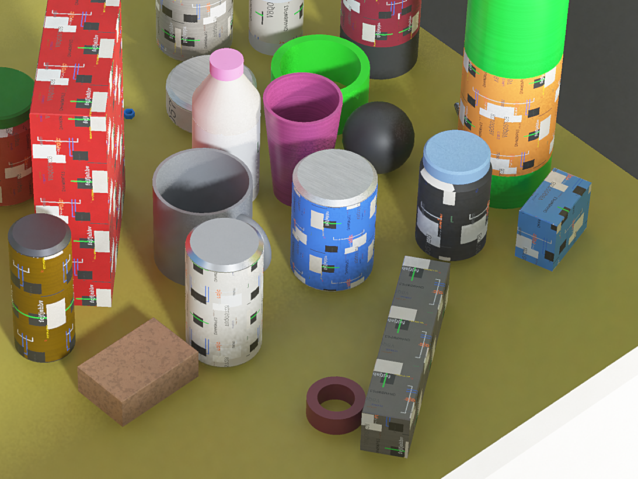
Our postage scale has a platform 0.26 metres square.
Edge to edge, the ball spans 0.07 metres.
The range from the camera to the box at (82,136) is 2.46 metres.
